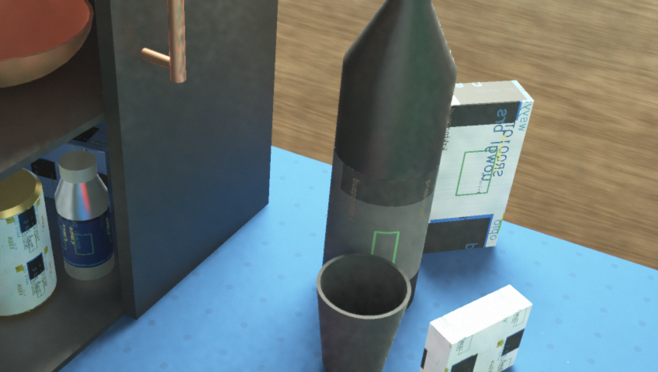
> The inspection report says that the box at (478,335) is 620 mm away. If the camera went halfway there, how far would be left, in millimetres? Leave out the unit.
310
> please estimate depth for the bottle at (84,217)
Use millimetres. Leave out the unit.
679
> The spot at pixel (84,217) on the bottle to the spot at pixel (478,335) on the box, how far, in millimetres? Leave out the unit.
336
